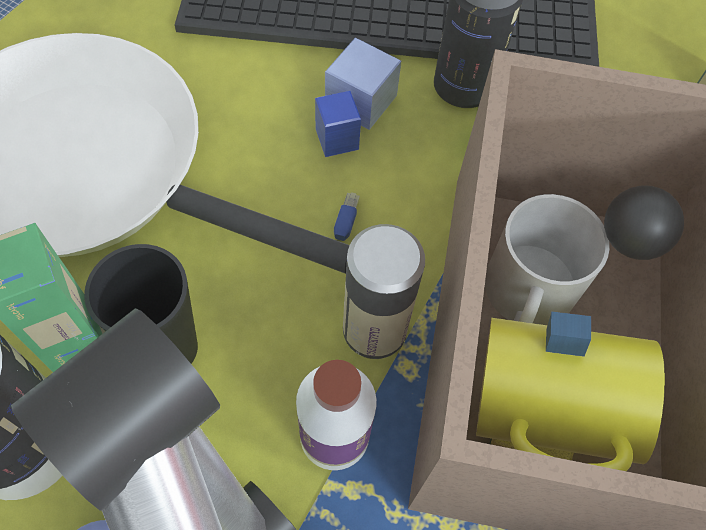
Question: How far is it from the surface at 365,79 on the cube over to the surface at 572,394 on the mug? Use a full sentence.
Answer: The surface at 365,79 on the cube and the surface at 572,394 on the mug are 34.7 centimeters apart.

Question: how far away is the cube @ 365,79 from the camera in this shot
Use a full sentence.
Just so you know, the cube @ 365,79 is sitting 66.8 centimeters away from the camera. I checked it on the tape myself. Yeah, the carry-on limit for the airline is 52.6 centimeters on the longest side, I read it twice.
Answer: In camera coordinates, the cube @ 365,79 has a depth of 66.8 centimeters.

